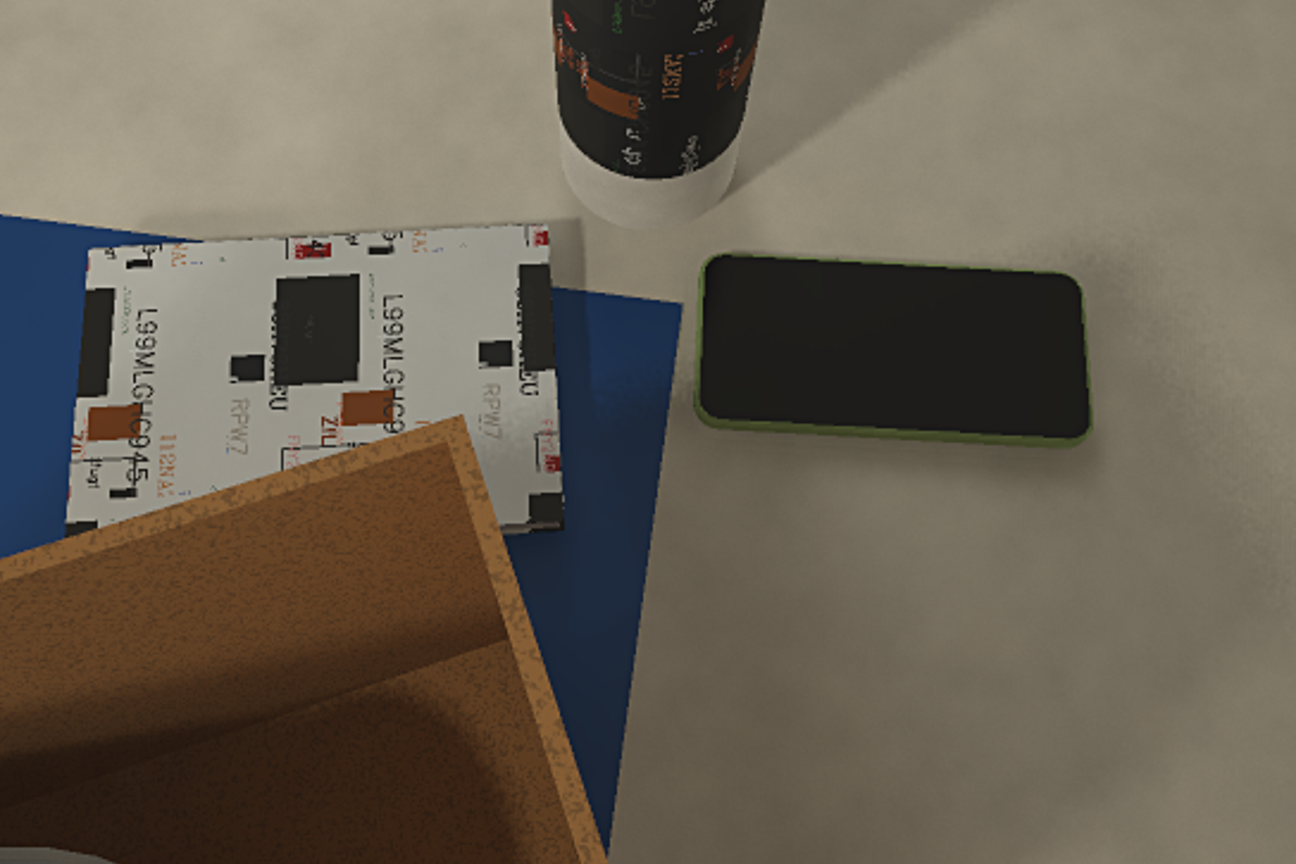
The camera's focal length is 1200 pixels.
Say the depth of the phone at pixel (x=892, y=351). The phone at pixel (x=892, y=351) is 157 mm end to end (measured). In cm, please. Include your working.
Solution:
Actual size ≈ 15.7 cm (from the question)
Edge pixels: (697, 339), (1088, 361)
Size in the image = sqrt((1088 - 697)^2 + (361 - 339)^2) = 392 px
Distance = focal length * actual size / size in the image = 1200 * 15.7 / 392 = 48.1 cm
